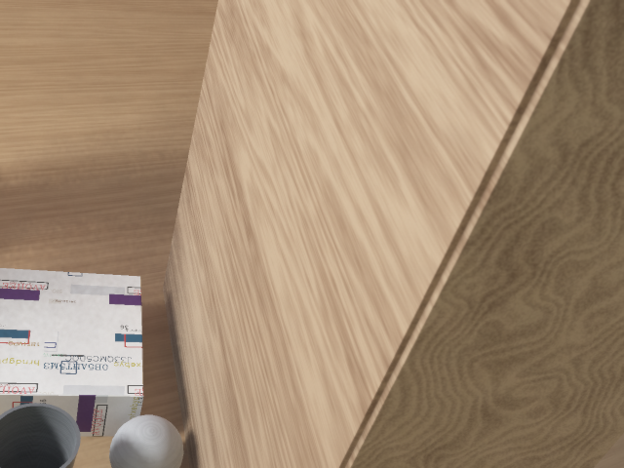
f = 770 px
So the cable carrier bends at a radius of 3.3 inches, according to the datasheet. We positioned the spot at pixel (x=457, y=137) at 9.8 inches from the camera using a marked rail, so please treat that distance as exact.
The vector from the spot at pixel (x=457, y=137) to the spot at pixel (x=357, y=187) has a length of 3.1 inches.
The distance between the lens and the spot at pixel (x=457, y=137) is 9.8 inches.
